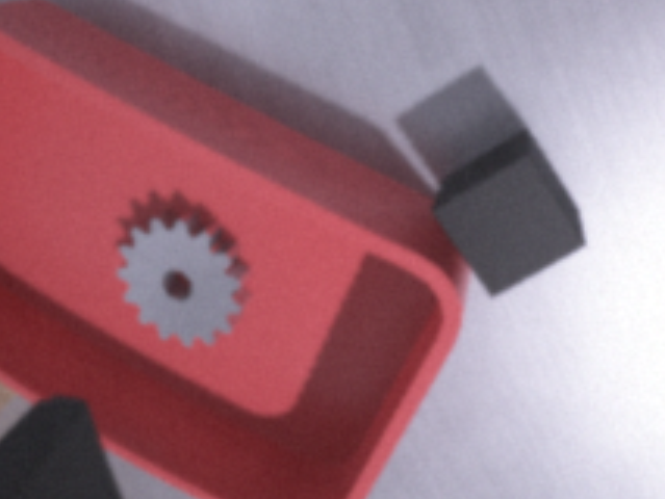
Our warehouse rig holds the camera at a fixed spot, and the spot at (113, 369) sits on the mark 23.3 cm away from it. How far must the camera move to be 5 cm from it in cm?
It works out to 18.3 cm.
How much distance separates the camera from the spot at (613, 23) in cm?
The camera is 16.2 cm from the spot at (613, 23).
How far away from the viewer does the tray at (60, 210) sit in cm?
22.1 cm from the camera.
